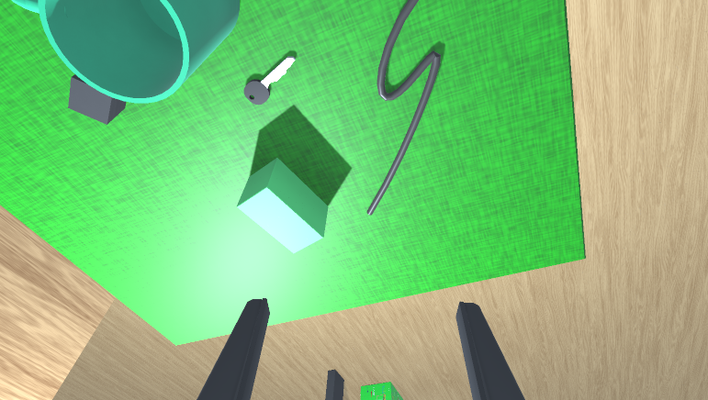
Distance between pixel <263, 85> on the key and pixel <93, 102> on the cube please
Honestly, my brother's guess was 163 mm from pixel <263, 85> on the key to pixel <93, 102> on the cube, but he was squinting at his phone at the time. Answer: 125 mm
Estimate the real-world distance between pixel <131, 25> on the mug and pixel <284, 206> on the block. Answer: 165 mm
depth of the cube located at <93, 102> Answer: 292 mm
